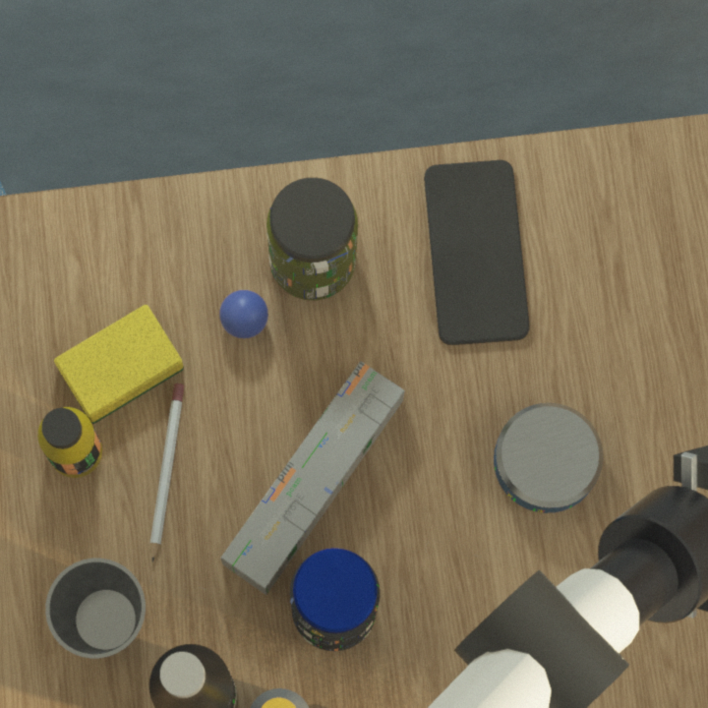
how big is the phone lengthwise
15 cm
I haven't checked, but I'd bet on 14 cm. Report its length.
15 cm
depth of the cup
168 cm
